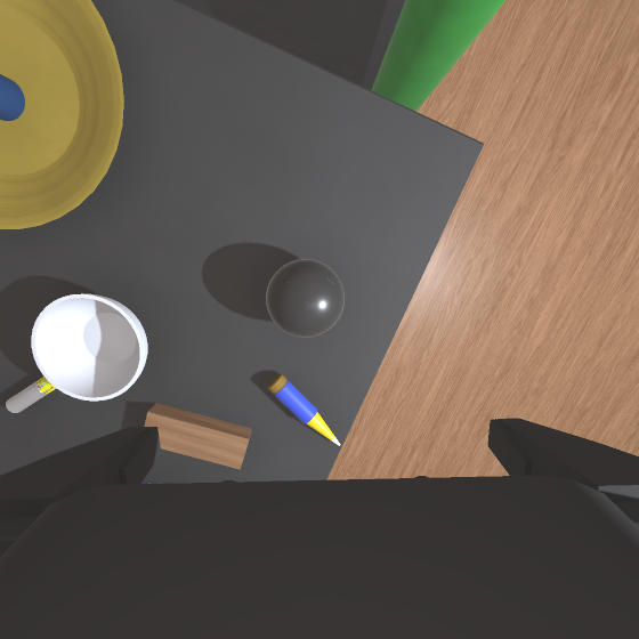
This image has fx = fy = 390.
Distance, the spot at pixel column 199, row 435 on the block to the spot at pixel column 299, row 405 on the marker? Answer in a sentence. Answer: My estimate is 9.1 centimeters.
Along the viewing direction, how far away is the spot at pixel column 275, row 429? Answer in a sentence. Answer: It's 35.7 centimeters away.
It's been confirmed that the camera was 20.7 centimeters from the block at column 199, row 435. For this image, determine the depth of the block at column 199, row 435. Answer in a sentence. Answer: That's 20.7 centimeters.
